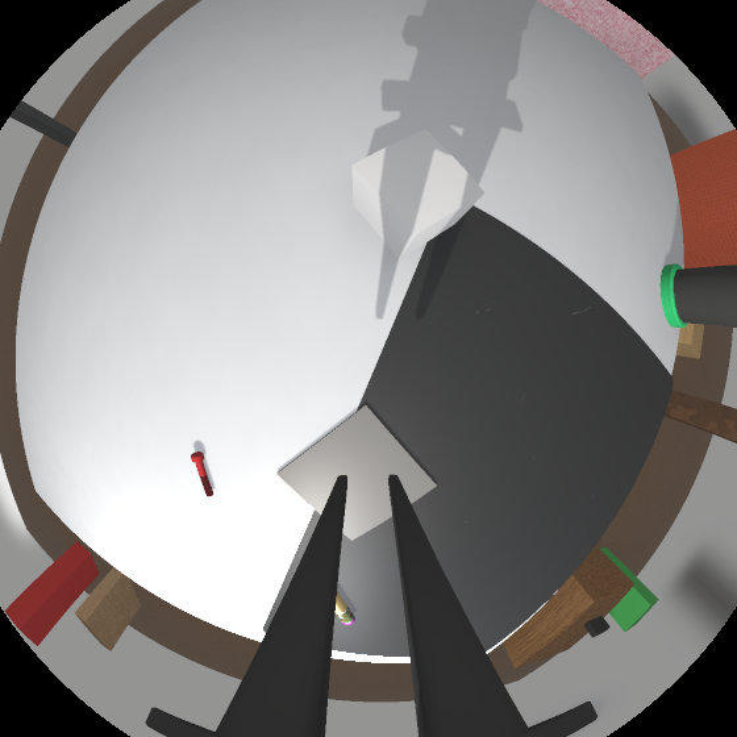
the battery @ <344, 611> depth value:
0.223 m
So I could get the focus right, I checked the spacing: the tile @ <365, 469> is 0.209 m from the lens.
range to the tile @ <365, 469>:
0.209 m
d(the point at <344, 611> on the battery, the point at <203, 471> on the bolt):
0.22 m
